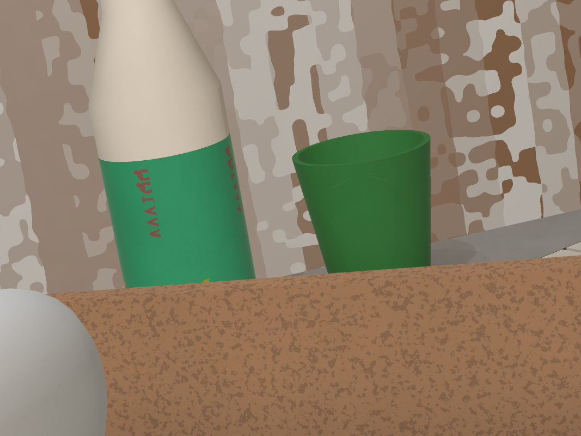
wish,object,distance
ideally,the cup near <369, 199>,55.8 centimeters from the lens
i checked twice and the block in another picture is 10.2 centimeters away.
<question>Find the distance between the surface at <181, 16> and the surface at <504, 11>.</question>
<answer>about 53.1 centimeters</answer>
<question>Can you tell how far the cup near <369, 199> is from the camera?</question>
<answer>about 71.4 centimeters</answer>
